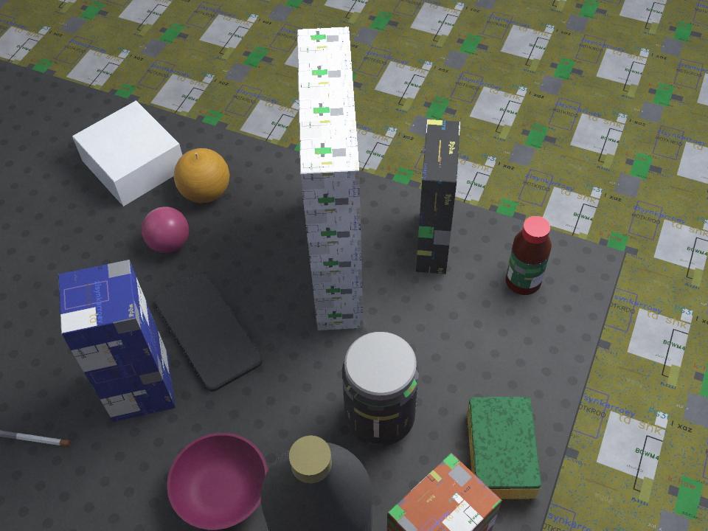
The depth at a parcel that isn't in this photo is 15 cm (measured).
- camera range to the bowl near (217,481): 93 cm
